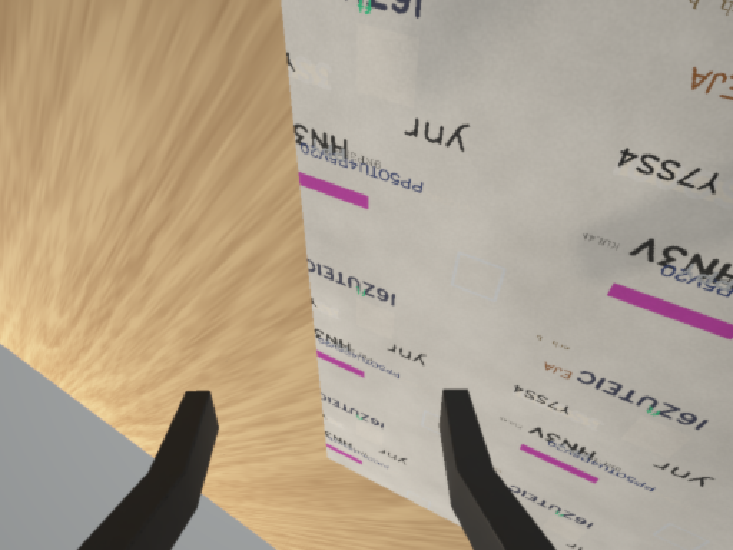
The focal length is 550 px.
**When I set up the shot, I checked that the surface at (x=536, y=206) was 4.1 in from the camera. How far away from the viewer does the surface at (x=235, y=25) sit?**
4.2 in

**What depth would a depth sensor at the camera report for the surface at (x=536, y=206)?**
4.1 in

